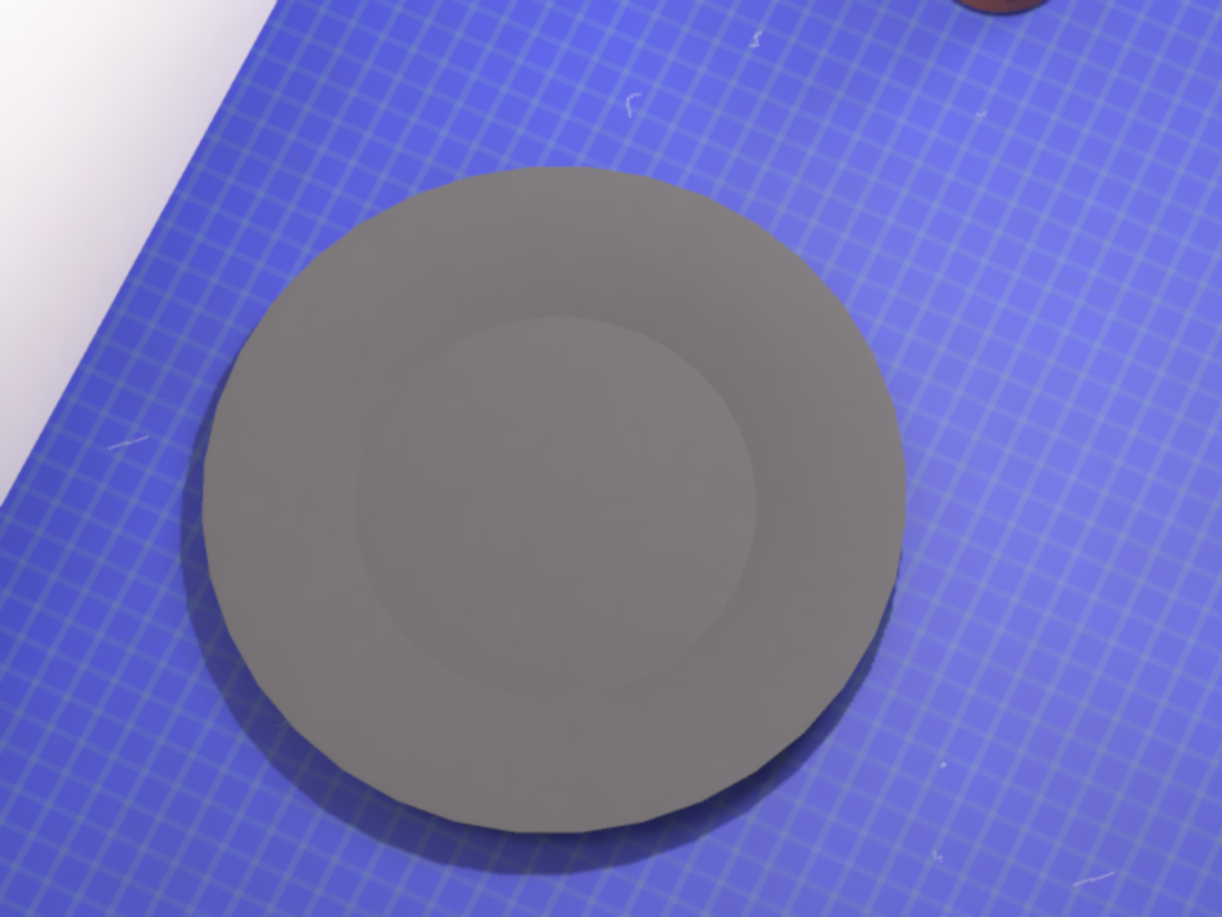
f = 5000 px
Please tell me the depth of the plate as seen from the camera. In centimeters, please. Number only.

167

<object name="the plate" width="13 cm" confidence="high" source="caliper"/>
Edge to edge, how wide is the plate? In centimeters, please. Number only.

13

